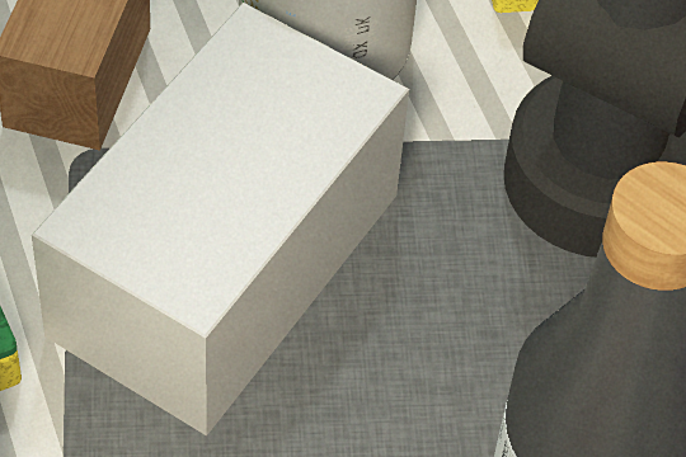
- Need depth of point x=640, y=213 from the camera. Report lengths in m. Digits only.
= 0.539
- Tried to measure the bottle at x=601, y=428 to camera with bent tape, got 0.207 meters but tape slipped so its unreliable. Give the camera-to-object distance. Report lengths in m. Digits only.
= 0.591
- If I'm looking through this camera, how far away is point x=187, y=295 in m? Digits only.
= 0.707
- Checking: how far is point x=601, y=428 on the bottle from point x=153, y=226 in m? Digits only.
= 0.203
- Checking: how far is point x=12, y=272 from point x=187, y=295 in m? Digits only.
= 0.115
